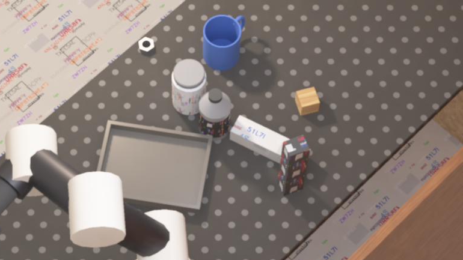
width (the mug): 0.08 m
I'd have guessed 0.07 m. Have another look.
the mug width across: 0.08 m
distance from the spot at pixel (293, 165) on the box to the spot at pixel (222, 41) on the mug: 0.43 m
